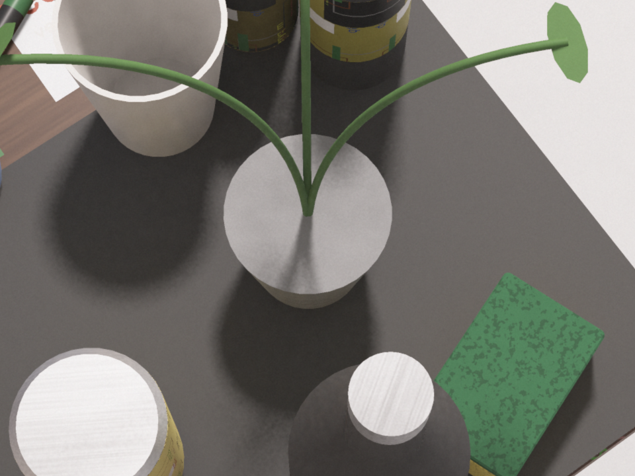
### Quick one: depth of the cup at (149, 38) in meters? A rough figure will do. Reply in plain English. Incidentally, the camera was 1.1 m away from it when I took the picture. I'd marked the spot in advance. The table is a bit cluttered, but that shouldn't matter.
It's 1.1 m away.

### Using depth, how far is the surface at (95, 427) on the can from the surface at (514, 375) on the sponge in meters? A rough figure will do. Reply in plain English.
I get 0.26 m.

